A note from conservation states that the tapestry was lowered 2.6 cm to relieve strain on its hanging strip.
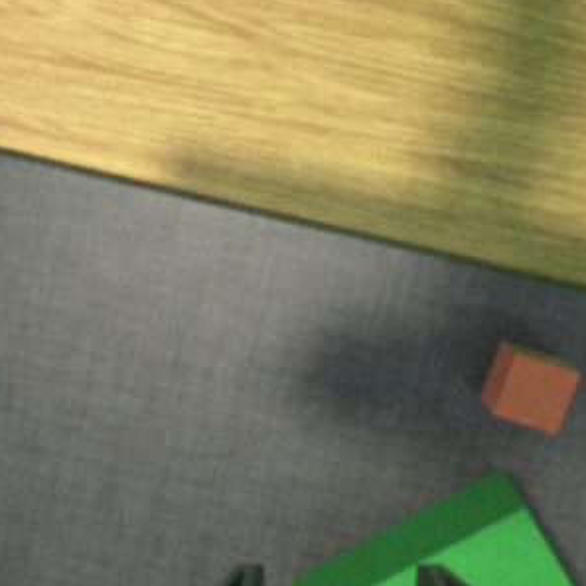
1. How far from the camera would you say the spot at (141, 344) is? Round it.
Measured from the camera, the spot at (141, 344) is 28 cm away.
